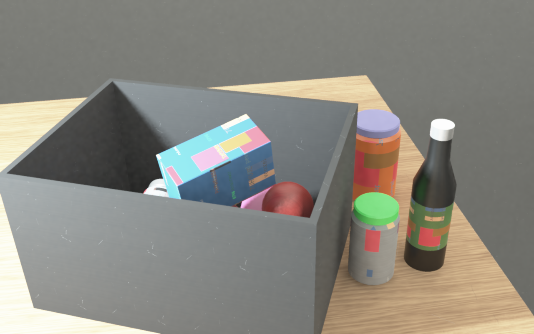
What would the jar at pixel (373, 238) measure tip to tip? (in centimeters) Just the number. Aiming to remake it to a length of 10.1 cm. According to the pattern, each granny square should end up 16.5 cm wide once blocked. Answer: 13.4
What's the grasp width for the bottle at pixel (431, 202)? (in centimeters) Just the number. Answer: 5.9
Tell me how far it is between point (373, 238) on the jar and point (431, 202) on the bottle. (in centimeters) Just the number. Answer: 9.6
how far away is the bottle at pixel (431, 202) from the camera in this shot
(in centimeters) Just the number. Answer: 87.6
